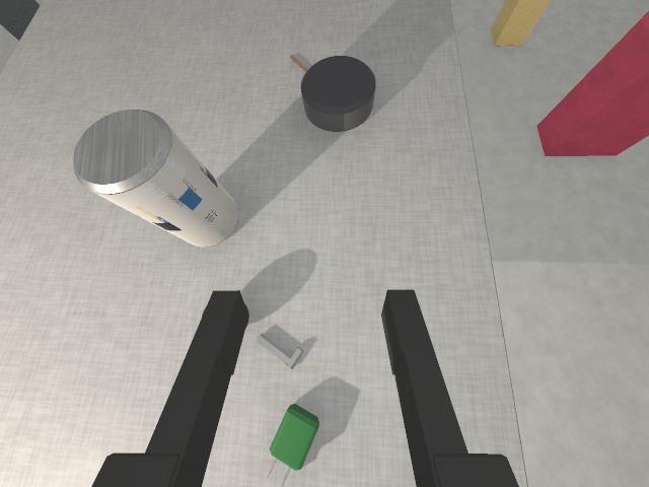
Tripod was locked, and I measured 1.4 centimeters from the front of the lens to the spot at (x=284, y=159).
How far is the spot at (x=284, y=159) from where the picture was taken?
Roughly 29.6 centimeters. The 1.4 centimeters figure must have the wrong number or unit.

